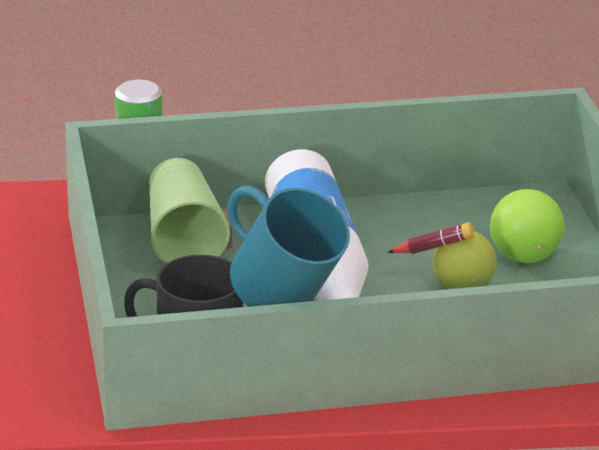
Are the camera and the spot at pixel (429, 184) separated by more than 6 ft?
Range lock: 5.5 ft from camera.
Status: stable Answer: no
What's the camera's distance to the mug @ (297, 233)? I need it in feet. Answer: roughly 4.7 ft
